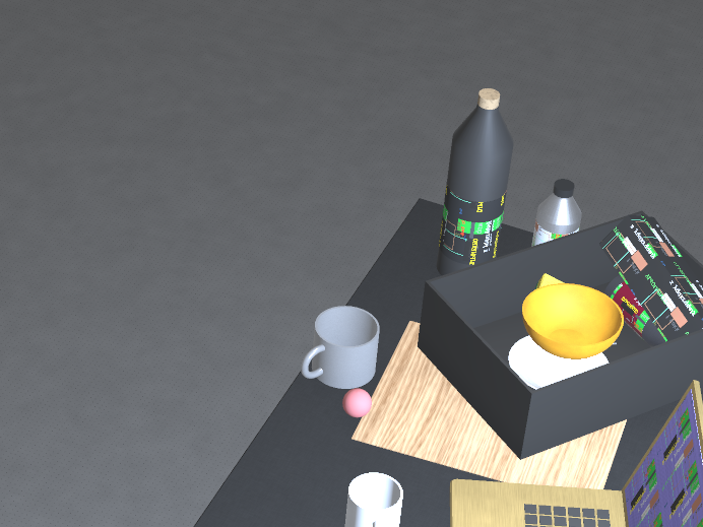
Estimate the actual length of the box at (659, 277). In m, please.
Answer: Looks like 0.2 metres.
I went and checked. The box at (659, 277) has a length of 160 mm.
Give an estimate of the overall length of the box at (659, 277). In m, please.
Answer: The answer is 0.16 metres.
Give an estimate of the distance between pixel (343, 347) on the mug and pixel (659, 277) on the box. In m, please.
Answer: I get 0.37 metres.
